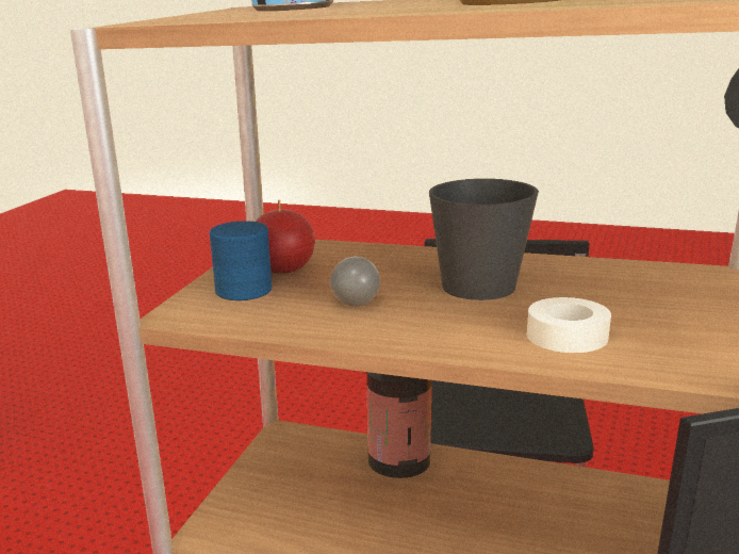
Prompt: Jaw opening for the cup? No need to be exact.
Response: It's about 3 inches across.

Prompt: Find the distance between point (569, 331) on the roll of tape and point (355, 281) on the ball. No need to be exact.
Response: Looks like 7 inches.

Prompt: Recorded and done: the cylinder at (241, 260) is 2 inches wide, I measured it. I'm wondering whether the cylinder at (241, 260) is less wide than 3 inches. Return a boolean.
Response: true

